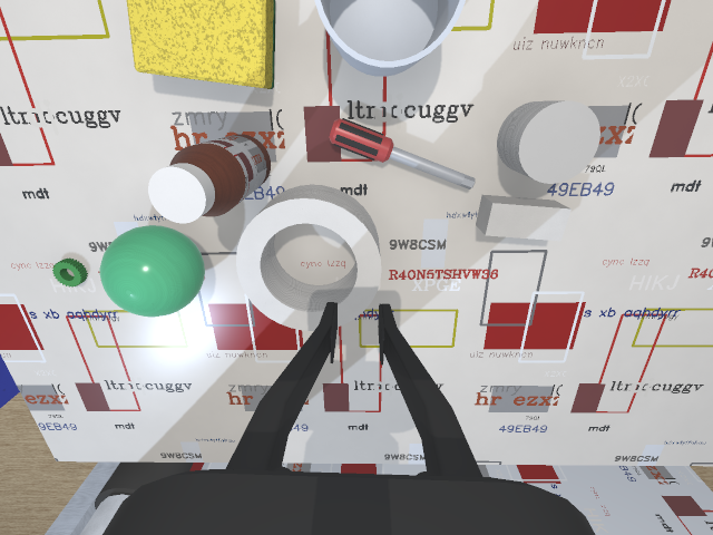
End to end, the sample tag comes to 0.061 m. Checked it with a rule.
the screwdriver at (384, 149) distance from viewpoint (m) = 0.272
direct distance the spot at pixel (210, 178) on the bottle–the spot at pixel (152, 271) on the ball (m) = 0.107
